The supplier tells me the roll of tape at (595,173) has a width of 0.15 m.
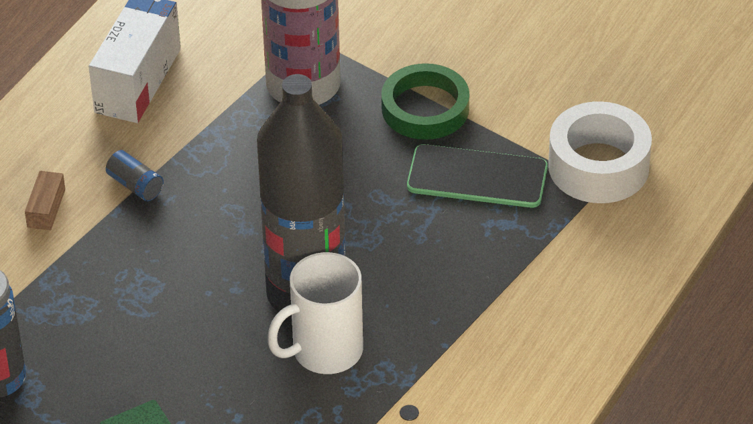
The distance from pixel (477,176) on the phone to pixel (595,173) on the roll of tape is 0.19 m.
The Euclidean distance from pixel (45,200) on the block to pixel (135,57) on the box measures 0.27 m.
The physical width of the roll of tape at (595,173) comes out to 0.15 m.
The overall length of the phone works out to 0.2 m.
